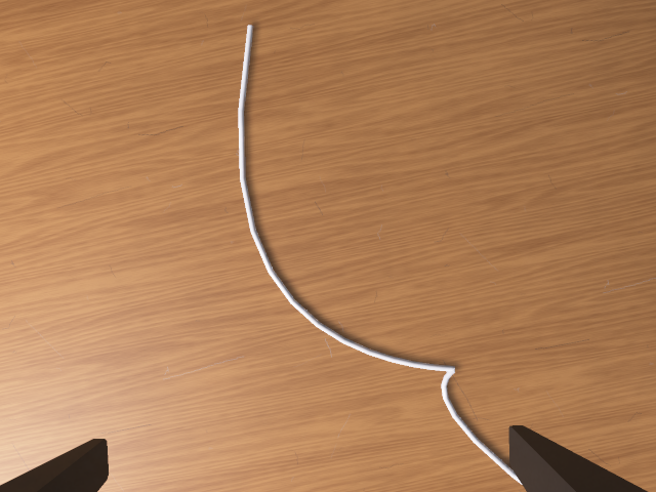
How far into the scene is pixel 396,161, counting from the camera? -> The range from the camera to pixel 396,161 is 36.3 cm.
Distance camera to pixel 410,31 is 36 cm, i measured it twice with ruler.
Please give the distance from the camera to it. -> Seen from the camera, pixel 410,31 lies at a depth of 36 cm.
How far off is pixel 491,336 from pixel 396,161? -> Measured point to point, pixel 396,161 and pixel 491,336 are 14 cm apart.
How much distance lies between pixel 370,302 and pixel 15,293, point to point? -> The straight-line distance between pixel 370,302 and pixel 15,293 is 25.5 cm.
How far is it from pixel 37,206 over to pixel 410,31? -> A string stretched from pixel 37,206 to pixel 410,31 would measure 29.2 cm.
